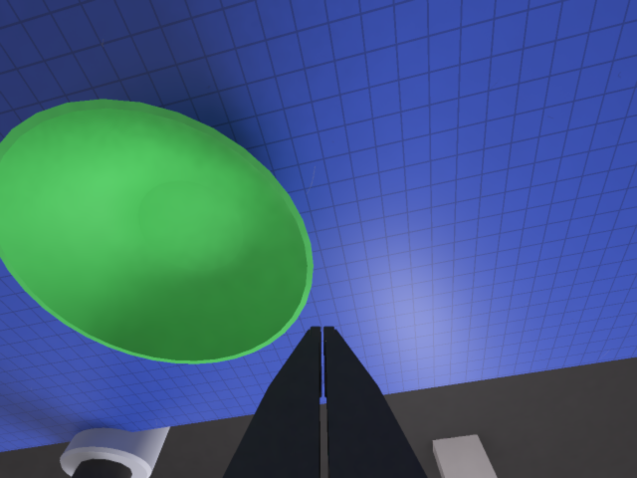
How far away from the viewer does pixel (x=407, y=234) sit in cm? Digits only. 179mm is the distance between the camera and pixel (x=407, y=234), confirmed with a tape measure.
17.9
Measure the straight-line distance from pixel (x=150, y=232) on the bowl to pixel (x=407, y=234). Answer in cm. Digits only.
16
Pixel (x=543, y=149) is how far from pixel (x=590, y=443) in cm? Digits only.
272.8
